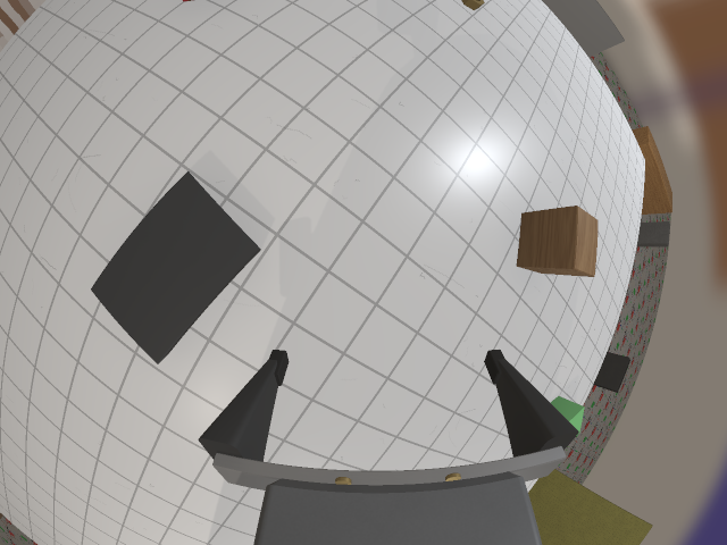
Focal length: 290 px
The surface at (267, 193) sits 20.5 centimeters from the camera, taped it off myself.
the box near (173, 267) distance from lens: 15.9 centimeters
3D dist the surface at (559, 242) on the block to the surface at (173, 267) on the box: 32 centimeters
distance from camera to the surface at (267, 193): 20.5 centimeters
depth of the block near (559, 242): 23.3 centimeters
